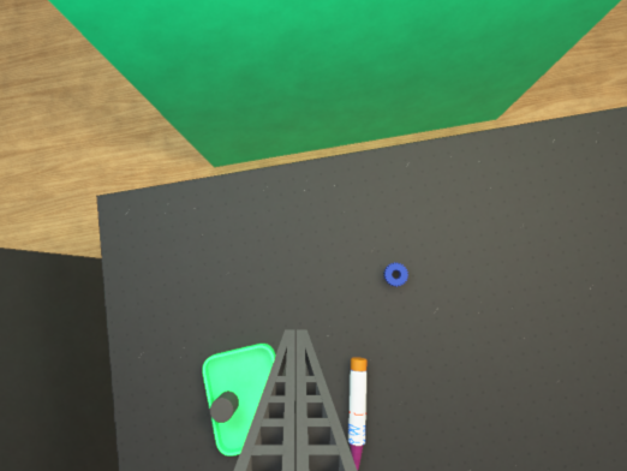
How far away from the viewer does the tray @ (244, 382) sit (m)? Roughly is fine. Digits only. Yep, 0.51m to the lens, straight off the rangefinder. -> 0.51
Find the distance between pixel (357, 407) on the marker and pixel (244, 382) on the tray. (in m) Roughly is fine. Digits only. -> 0.15
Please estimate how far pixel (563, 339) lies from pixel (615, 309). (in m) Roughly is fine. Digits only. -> 0.08
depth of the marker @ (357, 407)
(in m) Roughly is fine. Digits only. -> 0.49
